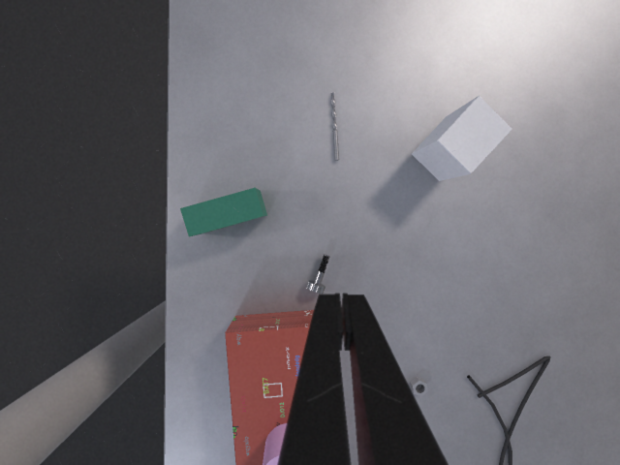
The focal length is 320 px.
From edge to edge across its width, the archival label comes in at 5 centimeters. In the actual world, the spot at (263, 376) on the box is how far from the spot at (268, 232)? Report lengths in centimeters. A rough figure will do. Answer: Roughly 14 centimeters in a straight line.
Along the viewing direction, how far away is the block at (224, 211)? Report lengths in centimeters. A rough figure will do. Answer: It's about 29 centimeters away.
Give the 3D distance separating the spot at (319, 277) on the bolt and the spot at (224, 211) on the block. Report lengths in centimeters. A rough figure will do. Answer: Roughly 12 centimeters in a straight line.
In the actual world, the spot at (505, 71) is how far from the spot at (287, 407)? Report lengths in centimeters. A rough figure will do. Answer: I'd say 41 centimeters.
